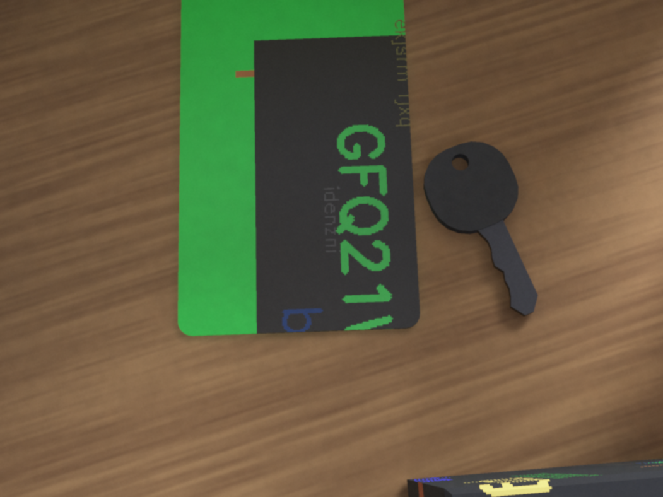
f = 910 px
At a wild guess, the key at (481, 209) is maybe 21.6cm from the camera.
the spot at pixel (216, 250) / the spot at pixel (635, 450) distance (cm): 10.2
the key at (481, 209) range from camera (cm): 20.4
